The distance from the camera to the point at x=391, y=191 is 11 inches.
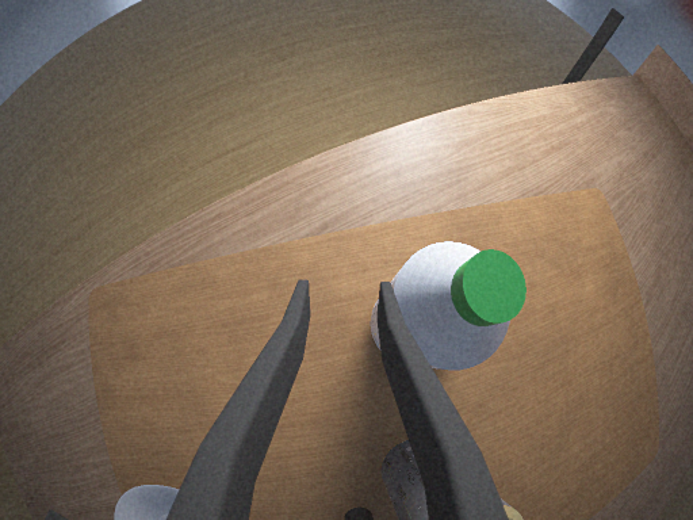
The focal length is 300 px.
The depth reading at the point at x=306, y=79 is 54.7 inches.
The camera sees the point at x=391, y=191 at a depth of 11 inches.
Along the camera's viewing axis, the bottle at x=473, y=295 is 4.1 inches out.
